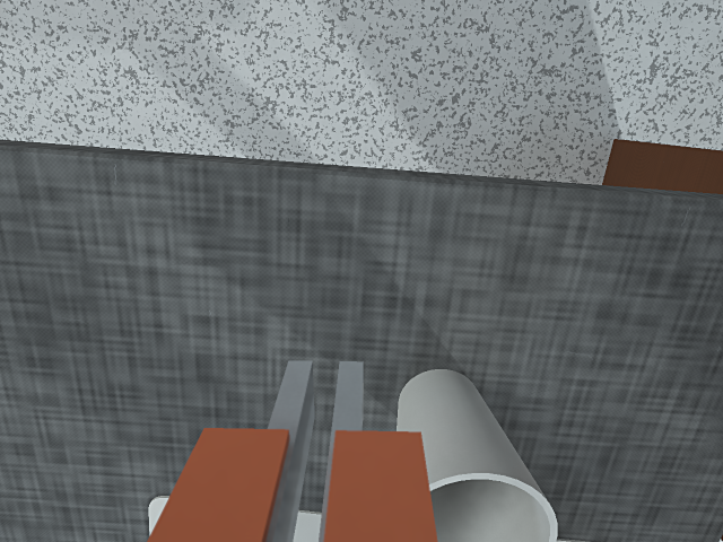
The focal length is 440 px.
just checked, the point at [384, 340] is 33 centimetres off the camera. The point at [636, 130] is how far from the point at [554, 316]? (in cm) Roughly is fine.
140 centimetres.
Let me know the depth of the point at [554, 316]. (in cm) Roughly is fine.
32 centimetres.
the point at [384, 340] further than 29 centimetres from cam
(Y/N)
Y.
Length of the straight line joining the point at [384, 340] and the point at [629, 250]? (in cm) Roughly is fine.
18 centimetres.
